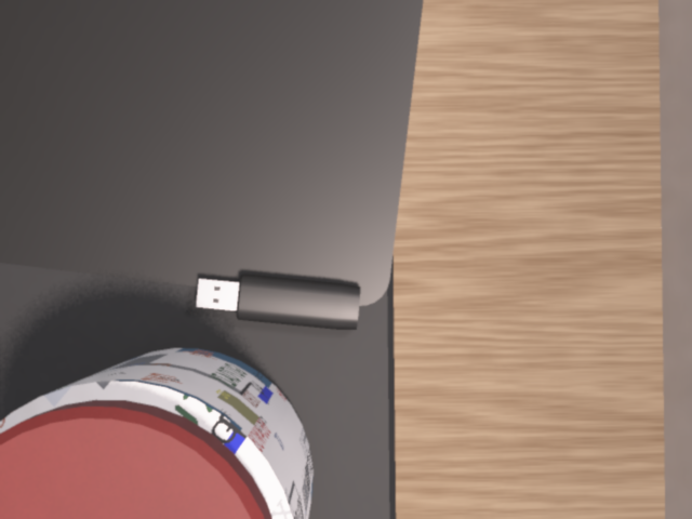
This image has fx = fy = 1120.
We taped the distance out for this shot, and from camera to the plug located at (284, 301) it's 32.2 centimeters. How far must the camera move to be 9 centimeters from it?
23.2 centimeters.

